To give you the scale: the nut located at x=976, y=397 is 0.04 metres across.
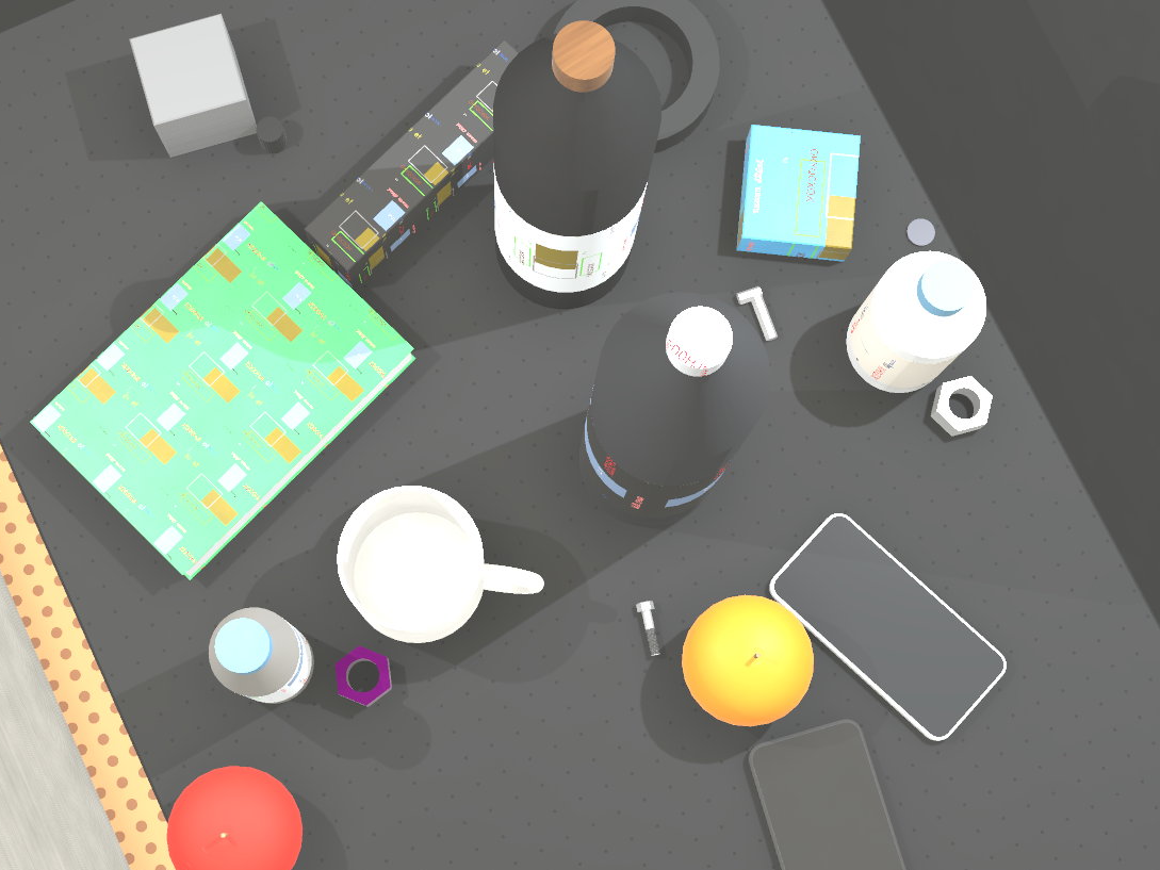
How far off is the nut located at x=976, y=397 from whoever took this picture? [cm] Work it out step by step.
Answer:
Actual size ≈ 4.0 cm (as stated)
Edges: (939, 385), (982, 425)
Size in pixels = sqrt((982 - 939)^2 + (425 - 385)^2) = 59 px
Focal length ≈ 1820 px
Distance from the camera = focal length * actual size / size in pixels = 1820 * 4.0 / 59 = 123.4 cm
